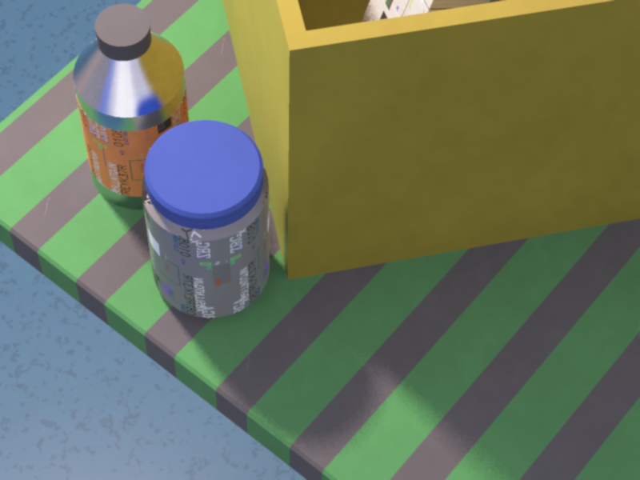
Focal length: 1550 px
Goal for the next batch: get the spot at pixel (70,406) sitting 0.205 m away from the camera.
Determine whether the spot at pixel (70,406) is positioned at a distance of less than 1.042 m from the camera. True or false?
false
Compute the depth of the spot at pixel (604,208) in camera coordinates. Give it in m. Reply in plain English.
The distance between the lens and the spot at pixel (604,208) is 0.934 m.
